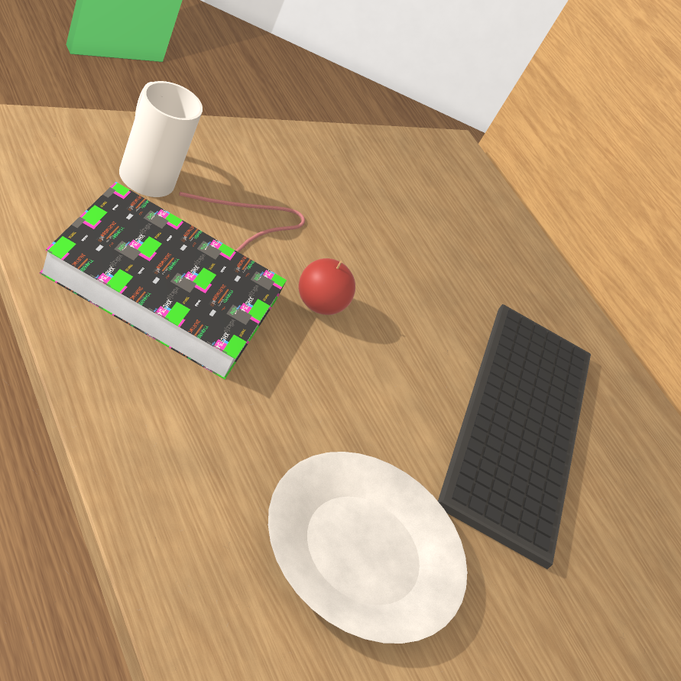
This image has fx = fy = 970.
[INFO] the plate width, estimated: 20 cm
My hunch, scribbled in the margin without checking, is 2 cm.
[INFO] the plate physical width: 20 cm
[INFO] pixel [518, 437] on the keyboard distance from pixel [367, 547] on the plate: 26.1 cm
